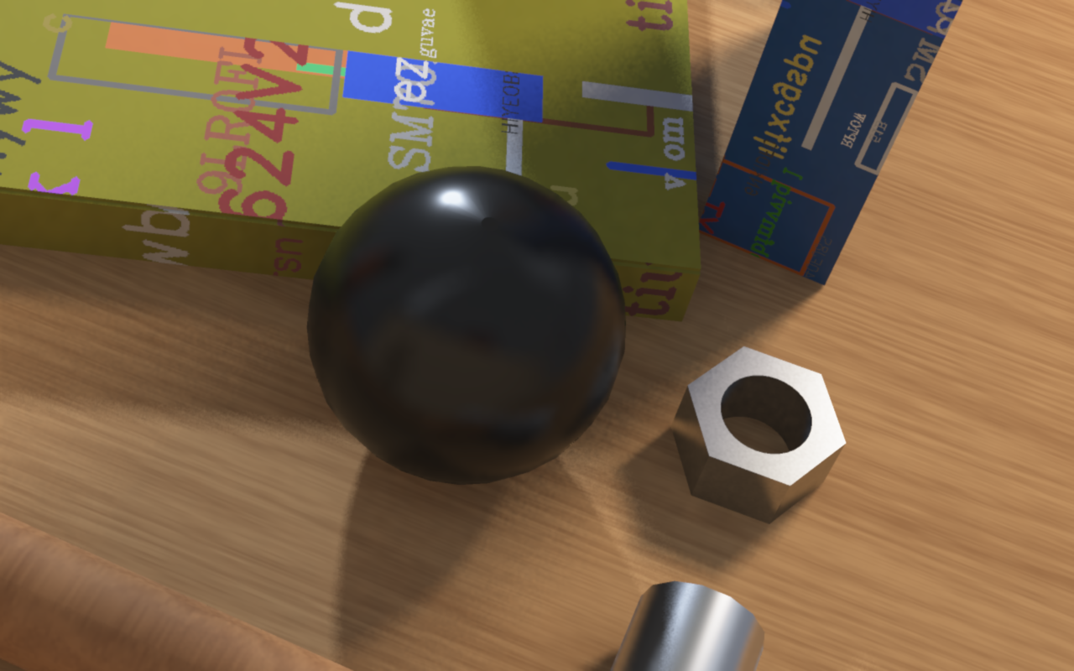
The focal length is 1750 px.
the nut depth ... 401 millimetres.
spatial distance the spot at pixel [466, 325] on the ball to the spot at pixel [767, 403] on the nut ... 96 millimetres.
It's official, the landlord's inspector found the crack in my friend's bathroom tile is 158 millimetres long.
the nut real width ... 36 millimetres.
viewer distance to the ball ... 334 millimetres.
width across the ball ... 65 millimetres.
